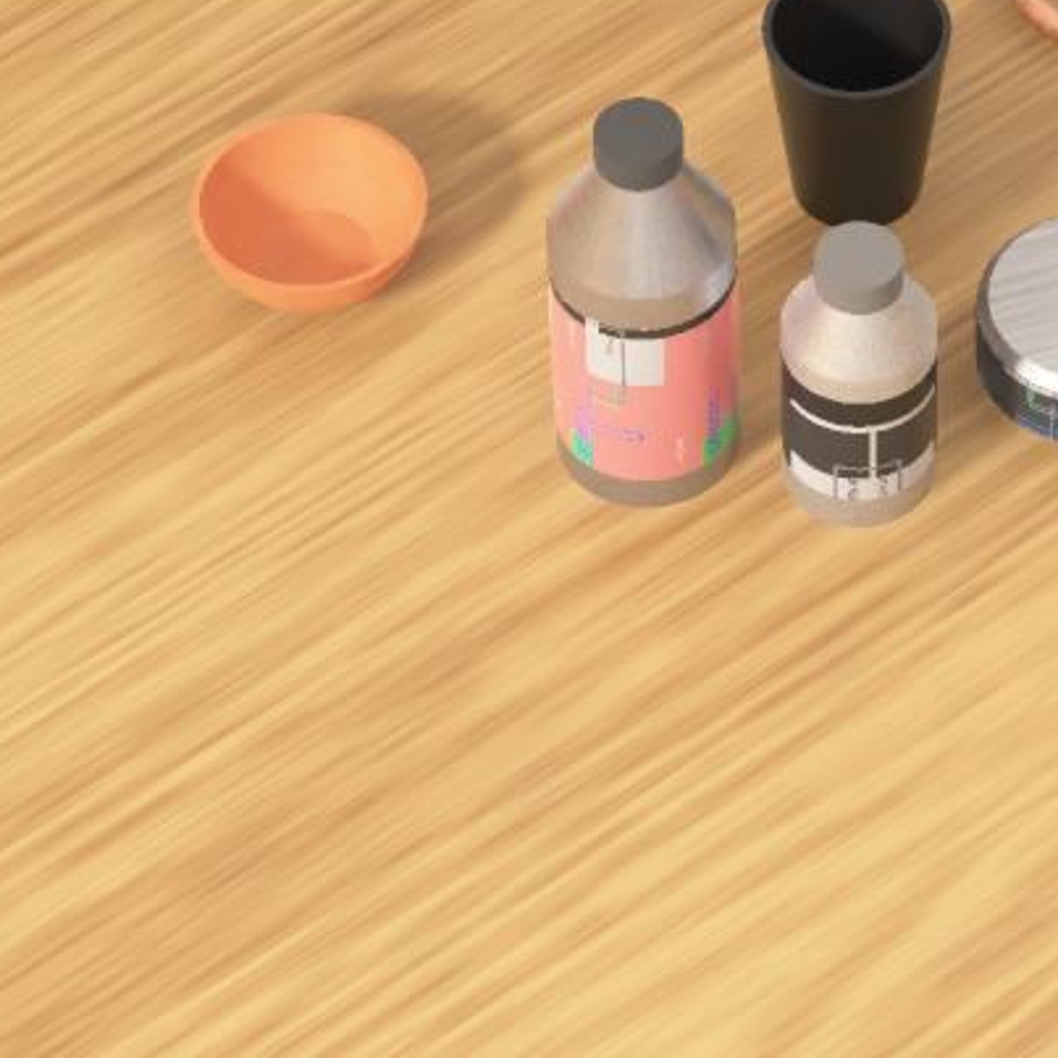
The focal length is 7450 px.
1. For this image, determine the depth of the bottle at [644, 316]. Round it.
248 centimetres
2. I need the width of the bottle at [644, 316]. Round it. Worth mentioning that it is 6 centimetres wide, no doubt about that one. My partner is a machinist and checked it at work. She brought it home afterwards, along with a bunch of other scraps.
6 centimetres
